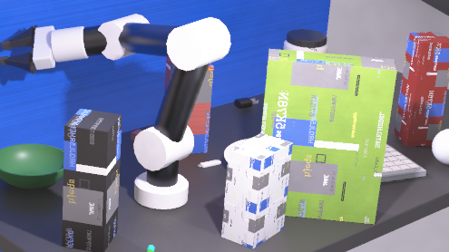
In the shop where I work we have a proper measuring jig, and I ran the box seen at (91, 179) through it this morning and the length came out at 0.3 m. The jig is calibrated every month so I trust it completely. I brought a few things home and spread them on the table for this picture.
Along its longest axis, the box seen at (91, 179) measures 0.3 m.
